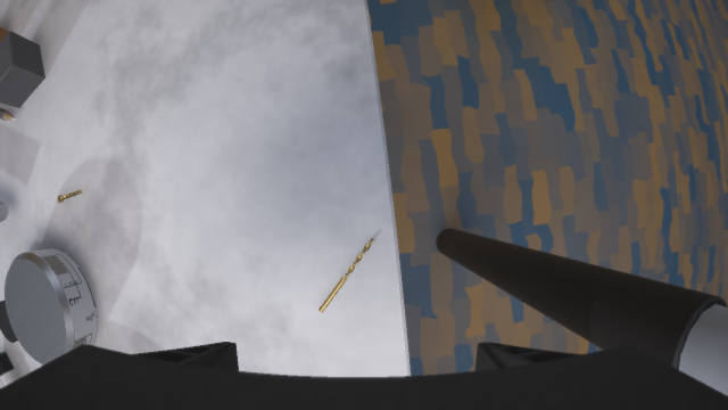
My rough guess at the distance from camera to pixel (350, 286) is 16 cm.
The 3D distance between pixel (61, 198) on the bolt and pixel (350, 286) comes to 22 cm.
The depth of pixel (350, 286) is 20 cm.
